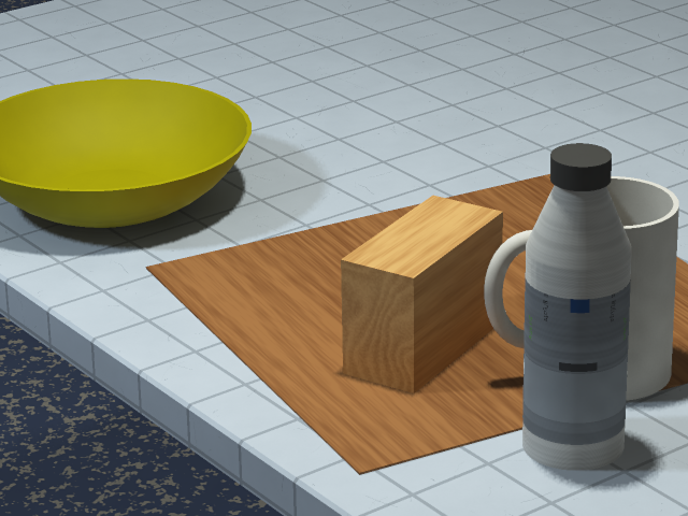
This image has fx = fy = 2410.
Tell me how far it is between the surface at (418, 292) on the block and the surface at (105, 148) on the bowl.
38 centimeters

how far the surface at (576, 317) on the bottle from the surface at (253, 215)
37.5 centimeters

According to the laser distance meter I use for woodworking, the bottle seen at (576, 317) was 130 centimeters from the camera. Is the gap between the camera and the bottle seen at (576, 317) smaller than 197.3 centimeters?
Yes

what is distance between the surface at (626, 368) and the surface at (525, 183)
38 centimeters

